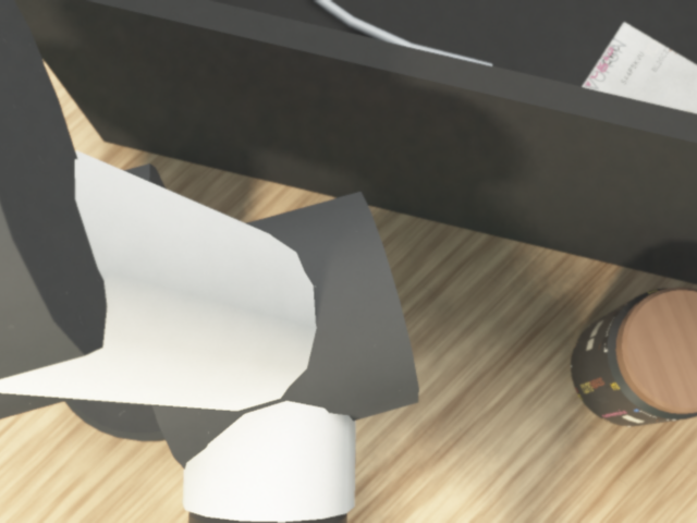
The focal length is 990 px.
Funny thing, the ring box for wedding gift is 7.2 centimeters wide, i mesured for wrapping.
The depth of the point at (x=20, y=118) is 20 centimeters.
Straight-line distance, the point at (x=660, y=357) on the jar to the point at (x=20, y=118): 38 centimeters.
